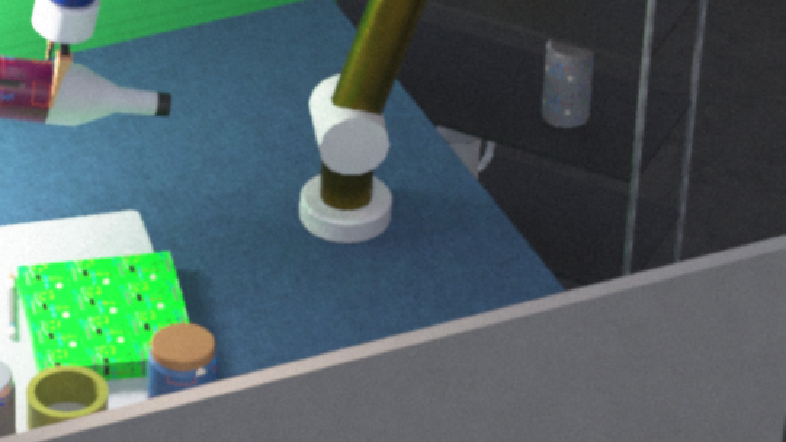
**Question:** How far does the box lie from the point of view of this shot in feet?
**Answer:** 16.1

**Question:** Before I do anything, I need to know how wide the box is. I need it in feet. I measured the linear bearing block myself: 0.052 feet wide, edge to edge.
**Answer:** 0.6

